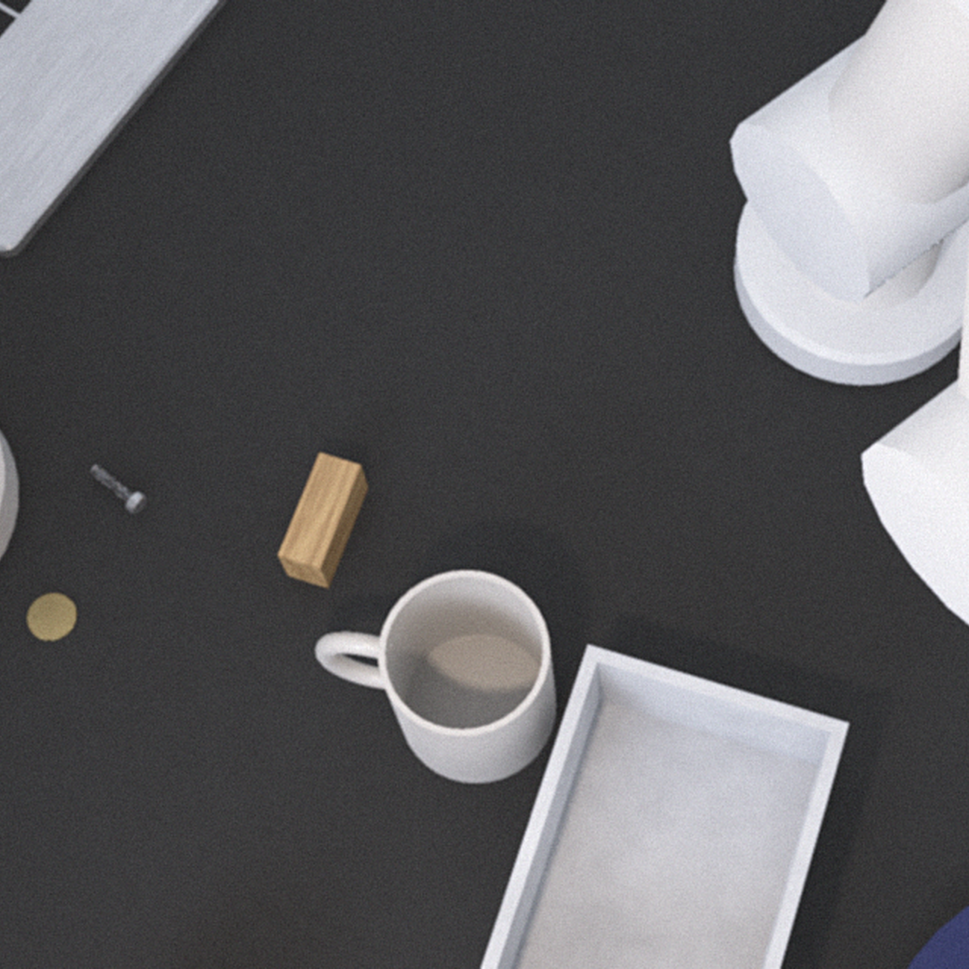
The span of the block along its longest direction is 64 millimetres.
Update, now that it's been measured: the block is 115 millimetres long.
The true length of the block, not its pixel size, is 115 millimetres.
